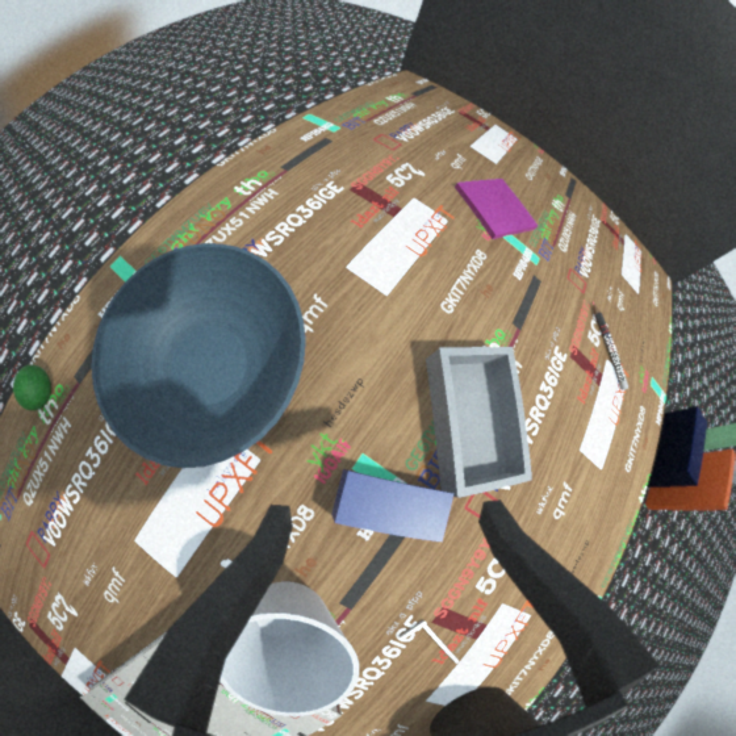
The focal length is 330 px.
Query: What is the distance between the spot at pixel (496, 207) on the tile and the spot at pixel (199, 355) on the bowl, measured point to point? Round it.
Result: roughly 34 cm
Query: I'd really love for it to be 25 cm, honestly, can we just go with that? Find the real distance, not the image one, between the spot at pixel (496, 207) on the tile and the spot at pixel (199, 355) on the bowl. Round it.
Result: roughly 34 cm
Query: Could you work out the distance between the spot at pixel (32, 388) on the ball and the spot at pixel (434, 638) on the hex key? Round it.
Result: roughly 39 cm
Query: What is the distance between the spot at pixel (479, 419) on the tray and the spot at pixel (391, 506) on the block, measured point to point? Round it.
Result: roughly 11 cm
